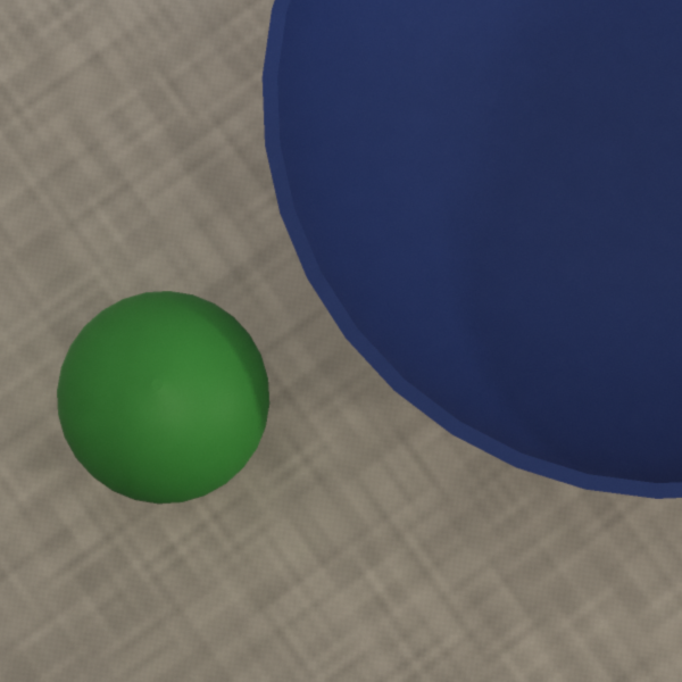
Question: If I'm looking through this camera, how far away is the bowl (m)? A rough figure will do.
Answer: Roughly 0.53 m

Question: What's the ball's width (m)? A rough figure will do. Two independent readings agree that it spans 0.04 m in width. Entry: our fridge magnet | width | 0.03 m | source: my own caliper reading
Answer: 0.04 m

